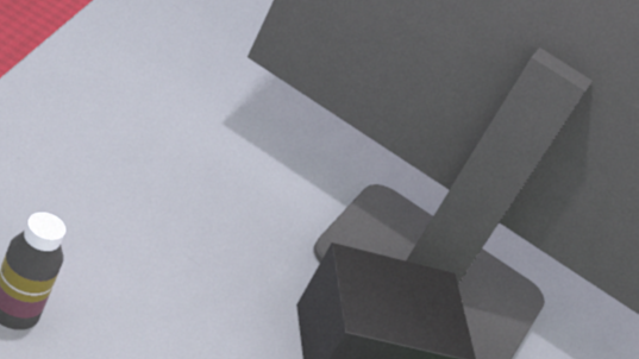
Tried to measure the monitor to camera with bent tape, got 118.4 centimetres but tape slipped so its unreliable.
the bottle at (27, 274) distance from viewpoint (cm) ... 113.5
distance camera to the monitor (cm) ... 132.3
